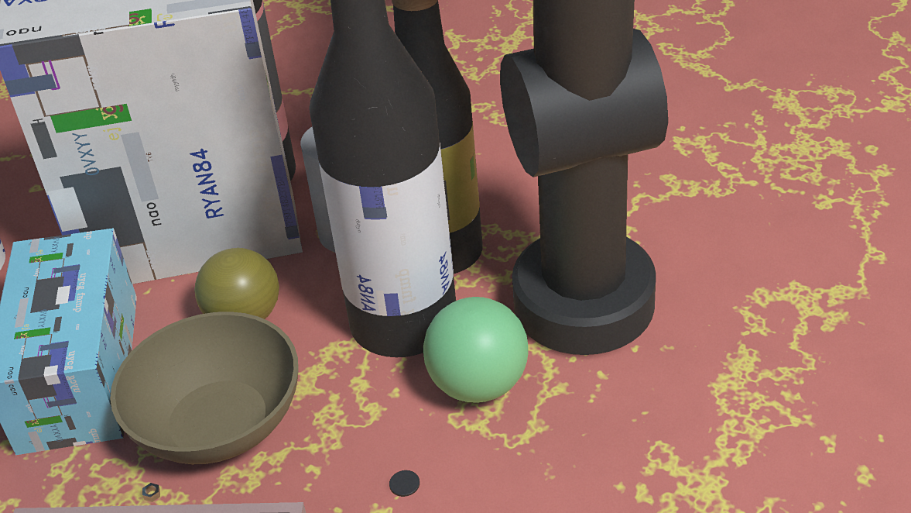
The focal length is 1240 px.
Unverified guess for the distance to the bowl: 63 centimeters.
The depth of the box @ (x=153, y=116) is 82 centimeters.
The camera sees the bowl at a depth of 82 centimeters.
